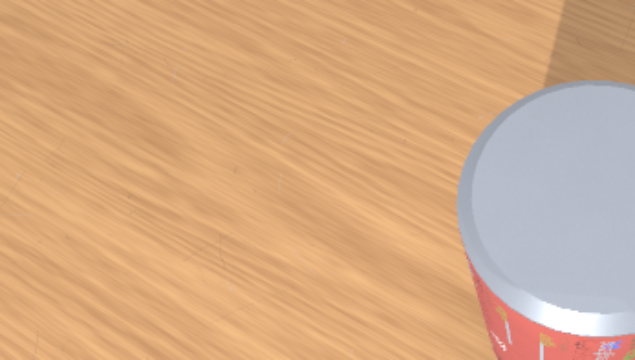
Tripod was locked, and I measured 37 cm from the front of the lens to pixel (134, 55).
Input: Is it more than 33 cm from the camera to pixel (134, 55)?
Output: yes
